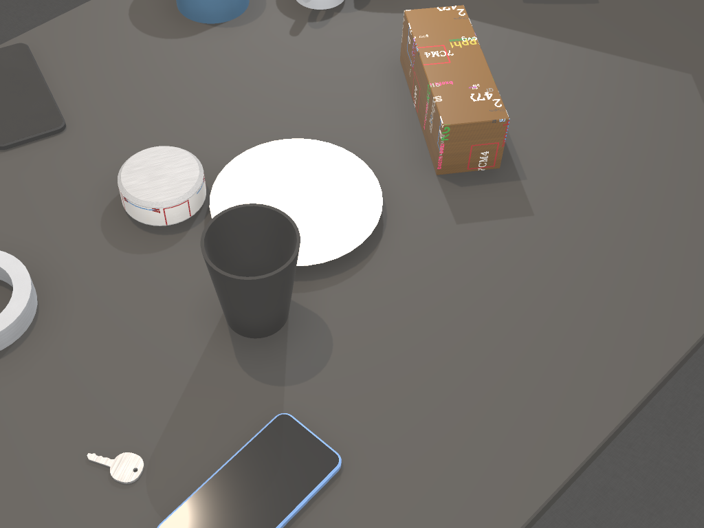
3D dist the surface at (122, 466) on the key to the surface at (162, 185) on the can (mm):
286
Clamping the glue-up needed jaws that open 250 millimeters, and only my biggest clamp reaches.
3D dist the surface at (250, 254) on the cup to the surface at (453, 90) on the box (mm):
282
